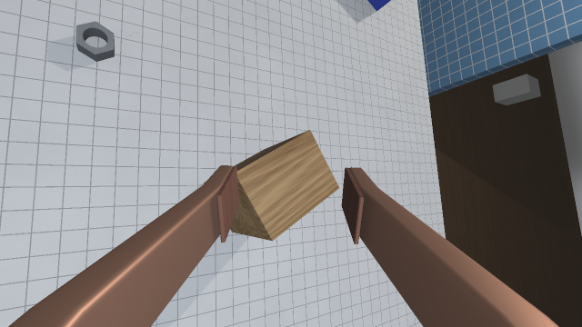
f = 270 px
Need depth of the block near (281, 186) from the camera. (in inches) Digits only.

6.2

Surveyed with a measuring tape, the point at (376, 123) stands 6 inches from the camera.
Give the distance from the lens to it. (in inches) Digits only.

6

